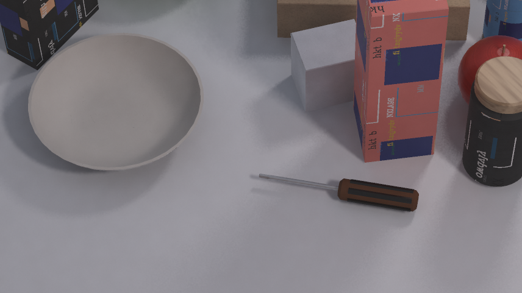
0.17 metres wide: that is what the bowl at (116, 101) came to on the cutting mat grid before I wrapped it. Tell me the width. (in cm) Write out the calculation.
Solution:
Real size = 17.0 cm (your figure)
So the width is 17.0 cm.
